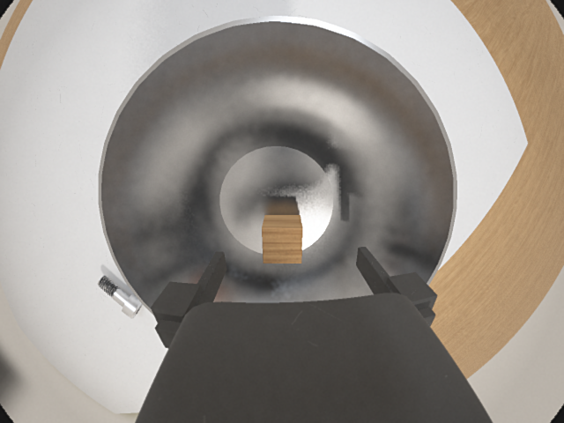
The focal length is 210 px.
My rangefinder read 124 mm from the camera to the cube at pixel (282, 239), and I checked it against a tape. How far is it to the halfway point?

62 mm

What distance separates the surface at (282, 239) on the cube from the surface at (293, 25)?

110 mm

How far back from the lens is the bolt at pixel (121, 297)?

161 mm

